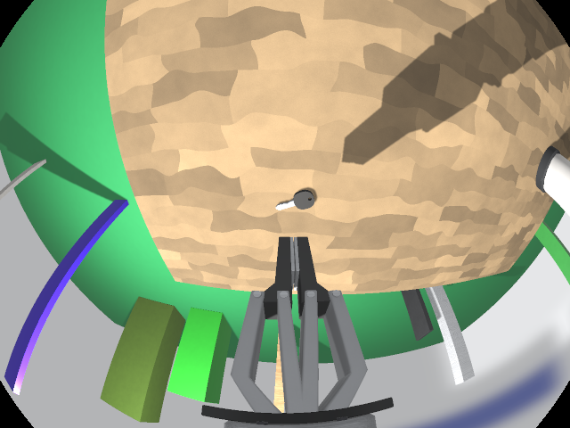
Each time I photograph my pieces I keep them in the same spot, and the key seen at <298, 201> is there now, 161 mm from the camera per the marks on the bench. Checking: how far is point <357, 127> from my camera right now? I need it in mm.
about 126 mm
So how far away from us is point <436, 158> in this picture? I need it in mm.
about 132 mm
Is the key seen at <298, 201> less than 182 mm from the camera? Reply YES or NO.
YES
